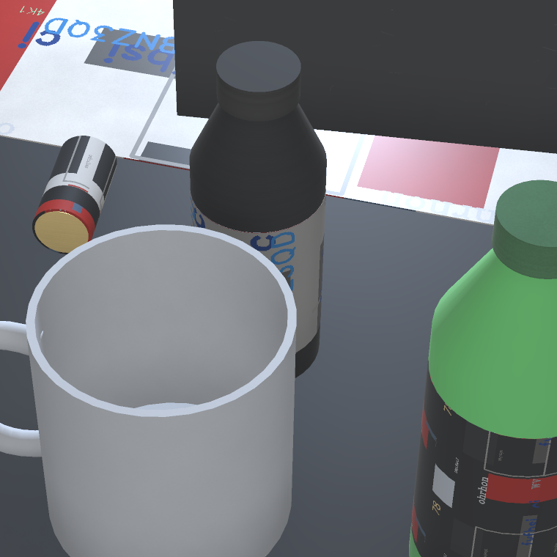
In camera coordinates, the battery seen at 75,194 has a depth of 73cm.
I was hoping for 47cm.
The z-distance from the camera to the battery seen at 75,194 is 73cm.
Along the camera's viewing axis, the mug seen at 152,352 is 66cm out.
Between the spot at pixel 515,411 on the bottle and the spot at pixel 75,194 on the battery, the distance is 27cm.
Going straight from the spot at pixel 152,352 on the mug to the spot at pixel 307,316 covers 6cm.
